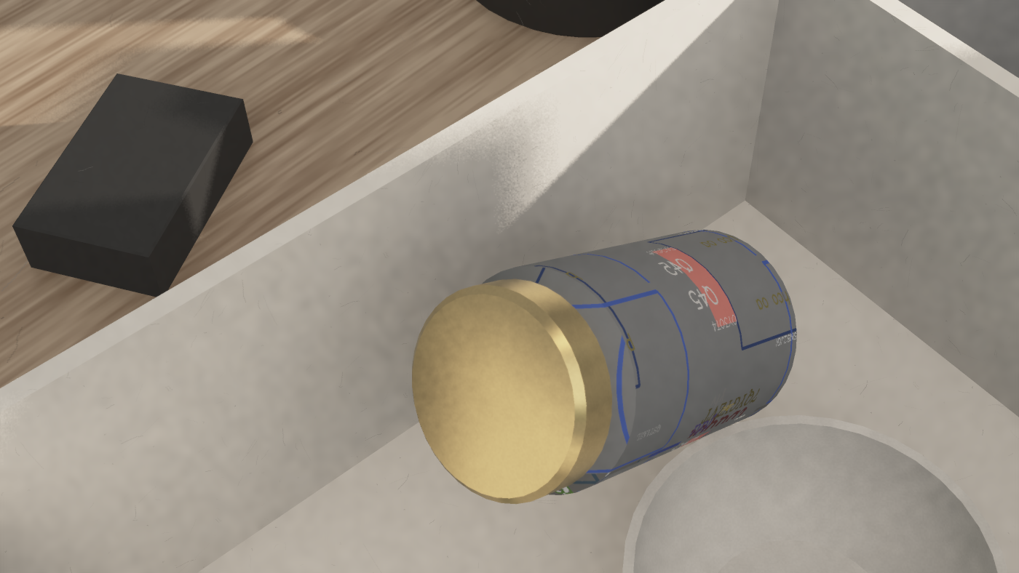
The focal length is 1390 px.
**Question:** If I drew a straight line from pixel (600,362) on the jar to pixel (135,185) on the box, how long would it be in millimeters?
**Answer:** 233 millimeters

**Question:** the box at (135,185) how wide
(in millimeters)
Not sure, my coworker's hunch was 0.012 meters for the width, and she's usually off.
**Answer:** 58 millimeters

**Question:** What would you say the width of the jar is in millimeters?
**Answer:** 58 millimeters

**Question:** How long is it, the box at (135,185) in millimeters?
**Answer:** 85 millimeters

